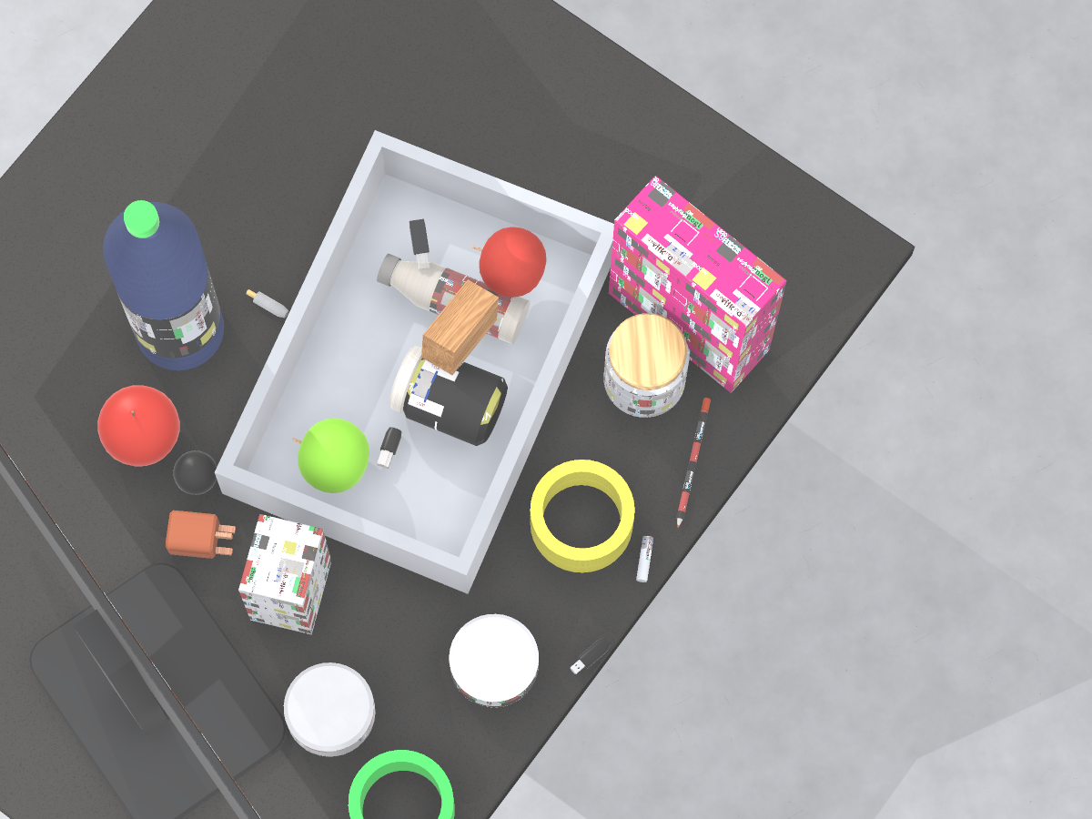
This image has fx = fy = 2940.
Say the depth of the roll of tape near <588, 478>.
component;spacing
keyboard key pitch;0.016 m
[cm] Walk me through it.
Actual span: about 9.8 cm
Edge pixels: (530, 515), (633, 515)
Apparent span = 633 - 530 = 103 px
Distance from the camera = focal length * actual span / apparent span = 2940 * 9.8 / 103 = 279.7 cm
